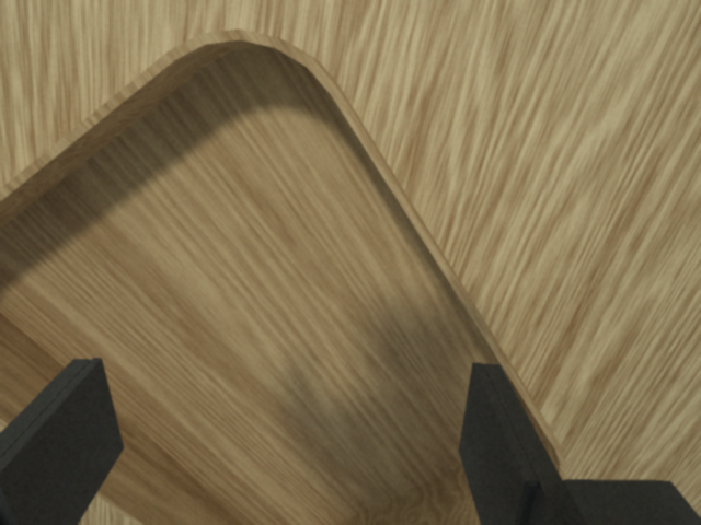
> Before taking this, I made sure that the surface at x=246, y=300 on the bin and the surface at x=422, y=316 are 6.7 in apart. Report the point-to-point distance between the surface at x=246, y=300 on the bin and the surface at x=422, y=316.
6.7 in
